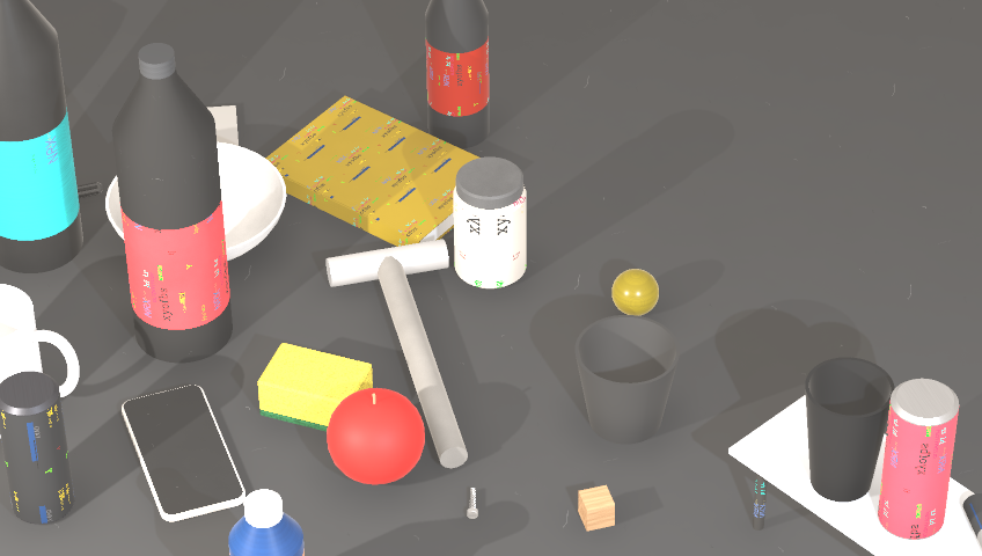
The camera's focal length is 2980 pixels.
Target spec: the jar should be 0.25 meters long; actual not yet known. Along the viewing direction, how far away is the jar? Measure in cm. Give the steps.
Physical span ≈ 12.1 cm
Opposite edges: (489, 156), (489, 287)
Apparent span = 287 - 156 = 131 px
Distance = focal length · physical span / apparent span = 2980 · 12.1 / 131 = 275.3 cm
